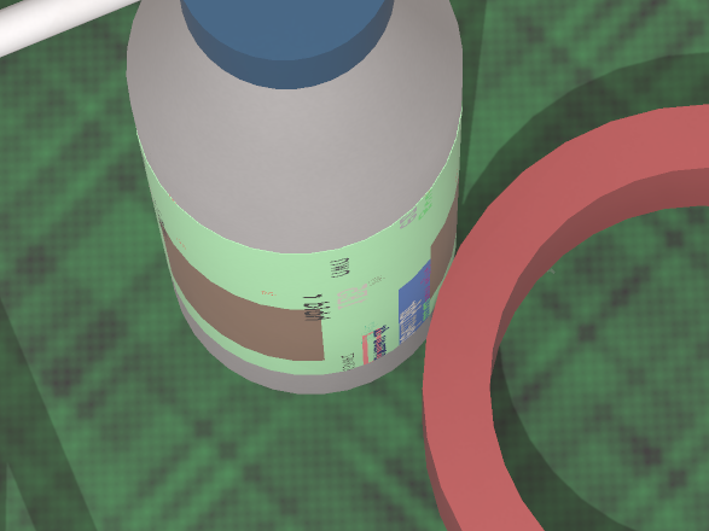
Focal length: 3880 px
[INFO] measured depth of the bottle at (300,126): 54.4 centimeters
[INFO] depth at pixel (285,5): 52.1 centimeters
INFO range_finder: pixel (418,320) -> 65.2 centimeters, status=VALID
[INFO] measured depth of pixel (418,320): 65.2 centimeters
